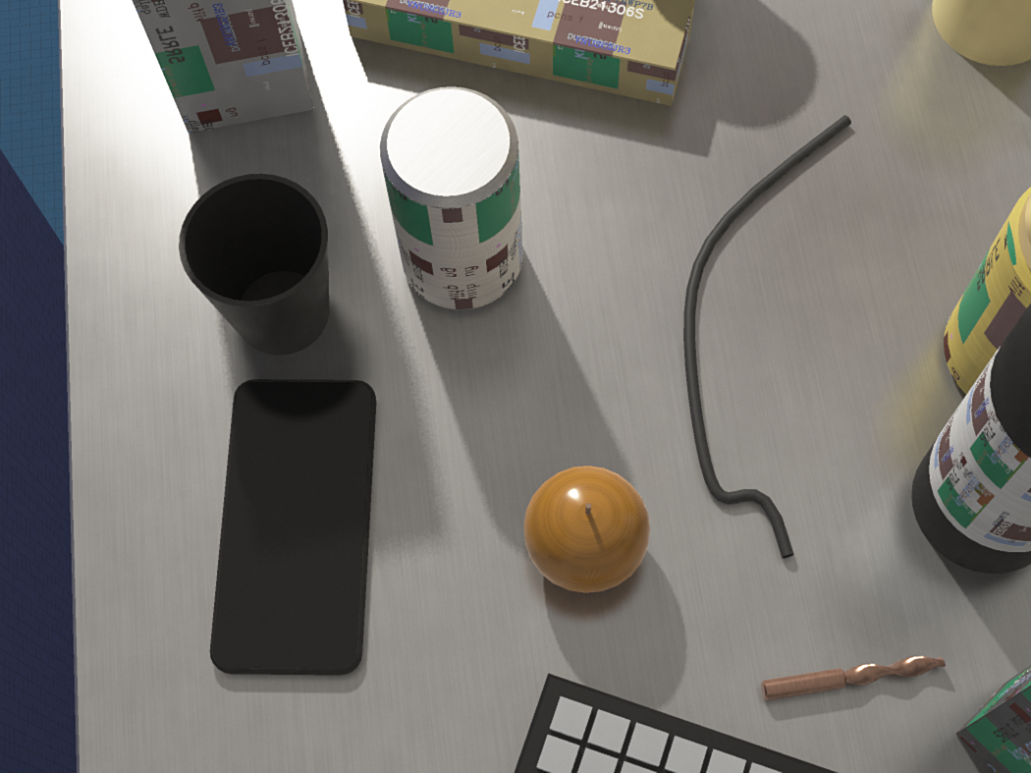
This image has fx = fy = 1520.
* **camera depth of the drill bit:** 28.8 inches.
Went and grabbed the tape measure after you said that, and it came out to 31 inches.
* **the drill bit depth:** 31 inches.
